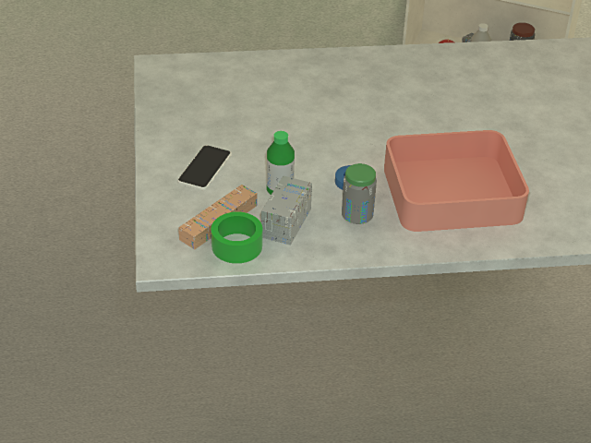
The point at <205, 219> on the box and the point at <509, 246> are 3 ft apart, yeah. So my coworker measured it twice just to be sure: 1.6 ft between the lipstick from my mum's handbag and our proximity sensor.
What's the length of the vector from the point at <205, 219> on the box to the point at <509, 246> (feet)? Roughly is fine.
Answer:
3 ft.
